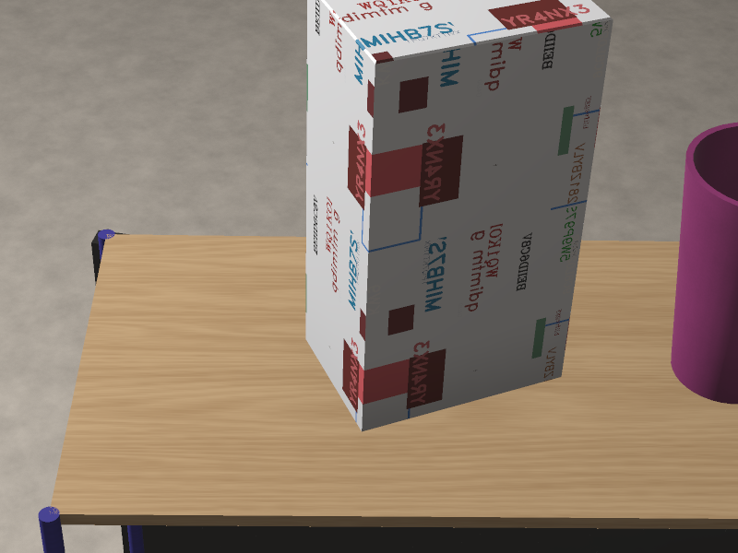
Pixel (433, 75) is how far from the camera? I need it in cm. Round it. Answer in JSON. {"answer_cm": 54}
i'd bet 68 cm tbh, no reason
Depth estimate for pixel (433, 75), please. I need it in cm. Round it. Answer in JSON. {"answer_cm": 54}
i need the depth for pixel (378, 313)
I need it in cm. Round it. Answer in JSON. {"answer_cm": 59}
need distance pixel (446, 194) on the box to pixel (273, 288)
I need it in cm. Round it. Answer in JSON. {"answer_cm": 16}
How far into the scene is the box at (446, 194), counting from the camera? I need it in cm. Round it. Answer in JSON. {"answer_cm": 57}
